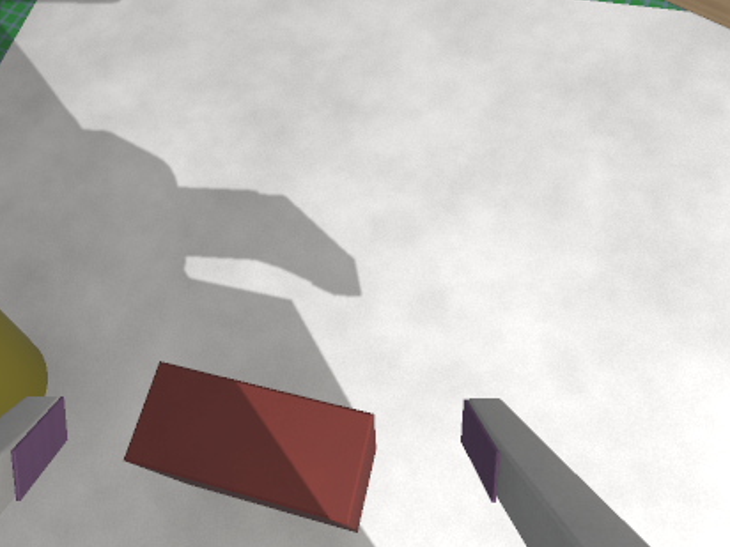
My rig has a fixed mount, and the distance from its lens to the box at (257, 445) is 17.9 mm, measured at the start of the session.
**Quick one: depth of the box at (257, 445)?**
I think there's been a mix-up: it looks like 17.9 cm, not 17.9 mm.

